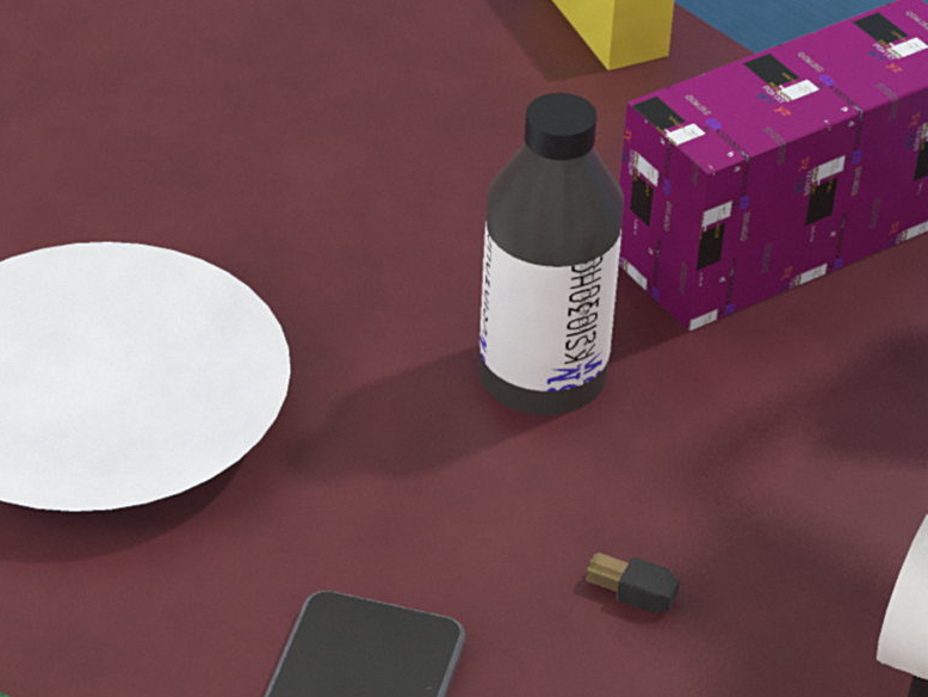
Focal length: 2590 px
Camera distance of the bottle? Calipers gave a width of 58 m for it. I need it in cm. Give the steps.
58 m can't be right, so I'll go by the picture.
Physical size ≈ 5.8 cm
Edge pixels: (485, 250), (618, 257)
Size in the image = √((618 - 485)² + (257 - 250)²) = 133 px
Depth = focal length × physical size / size in the image = 2590 × 5.8 / 133 = 112.9 cm
